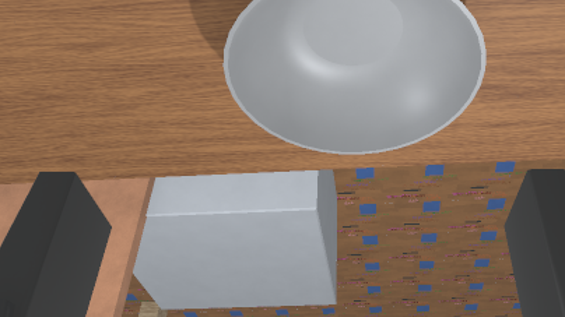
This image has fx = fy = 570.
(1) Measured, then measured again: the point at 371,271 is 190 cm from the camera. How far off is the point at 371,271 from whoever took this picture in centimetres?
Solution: 190 centimeters
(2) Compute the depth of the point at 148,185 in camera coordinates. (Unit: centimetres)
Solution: 109.8 centimeters
